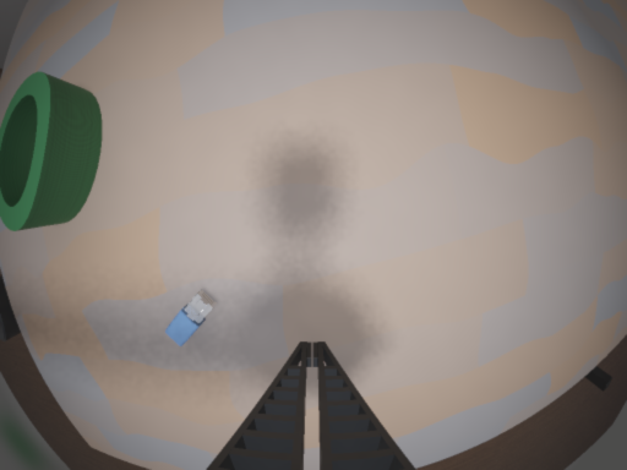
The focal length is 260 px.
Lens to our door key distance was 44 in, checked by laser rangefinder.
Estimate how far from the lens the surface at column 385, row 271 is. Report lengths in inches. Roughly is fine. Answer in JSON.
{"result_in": 5}
